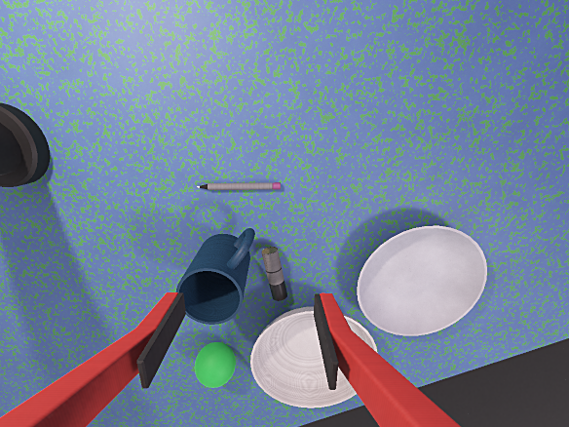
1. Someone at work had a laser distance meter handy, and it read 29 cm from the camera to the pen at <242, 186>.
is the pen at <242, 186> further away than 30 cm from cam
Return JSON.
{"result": false}
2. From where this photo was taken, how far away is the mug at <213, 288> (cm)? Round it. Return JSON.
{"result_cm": 31}
